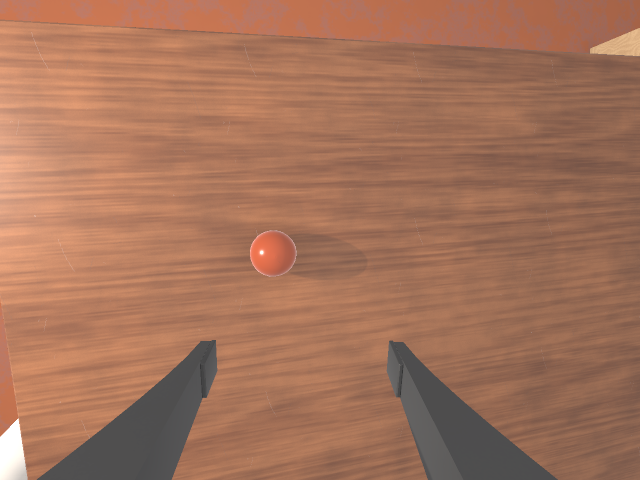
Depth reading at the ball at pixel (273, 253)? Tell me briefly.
0.338 metres or so.
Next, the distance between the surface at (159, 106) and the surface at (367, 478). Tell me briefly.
About 0.47 metres.
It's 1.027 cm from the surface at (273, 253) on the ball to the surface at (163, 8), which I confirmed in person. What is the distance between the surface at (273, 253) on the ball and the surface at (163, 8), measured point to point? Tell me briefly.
It looks closer to 1.027 metres, so I'd double-check that 1.027 cm.
